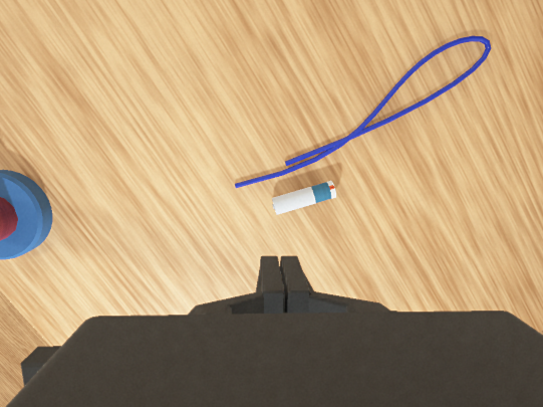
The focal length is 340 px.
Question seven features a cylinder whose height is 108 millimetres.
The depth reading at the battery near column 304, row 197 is 344 millimetres.
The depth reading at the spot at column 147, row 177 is 349 millimetres.
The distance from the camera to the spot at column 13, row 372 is 1144 millimetres.
